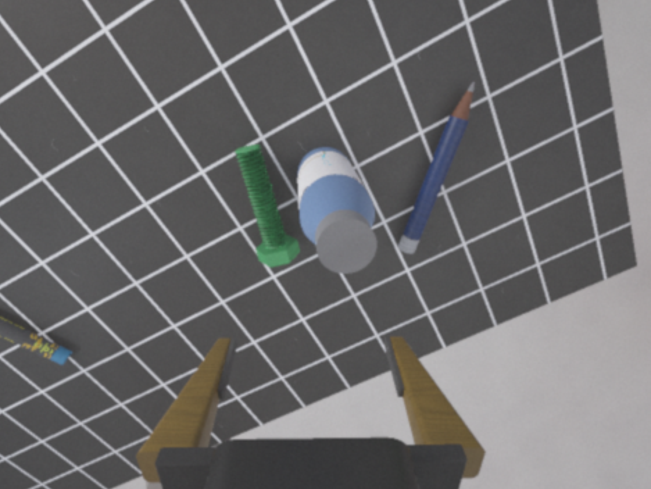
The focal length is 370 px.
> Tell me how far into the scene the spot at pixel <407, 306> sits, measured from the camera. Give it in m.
0.37 m
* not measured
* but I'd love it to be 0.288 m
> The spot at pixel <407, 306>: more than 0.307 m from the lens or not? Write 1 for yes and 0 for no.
1
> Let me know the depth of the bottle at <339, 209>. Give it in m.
0.194 m
